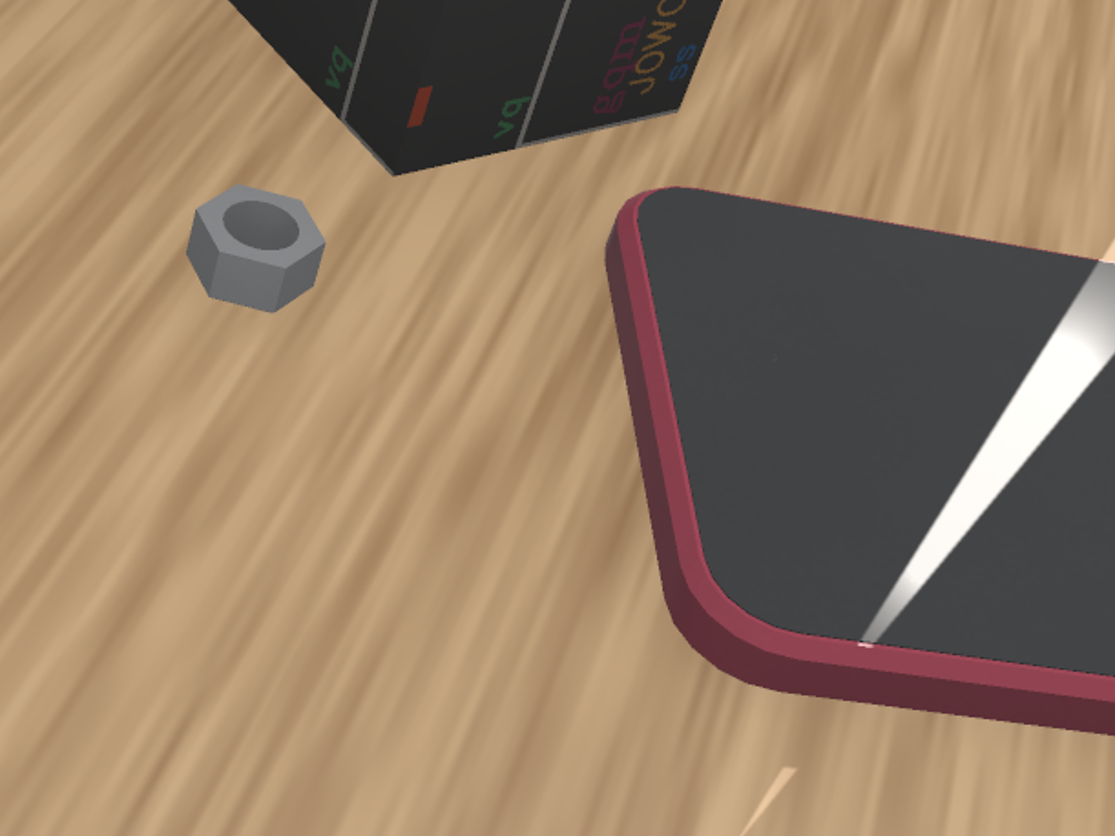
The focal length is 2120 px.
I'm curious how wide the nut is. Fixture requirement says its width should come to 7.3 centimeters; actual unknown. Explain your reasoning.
Distance from the camera ≈ 23.3 cm
Edges: (190, 232), (317, 264)
Apparent span = √((317 − 190)² + (264 − 232)²) = 131 px
Actual span = distance from the camera × apparent span ÷ focal length = 23.3 × 131 ÷ 2120 = 1.4 cm
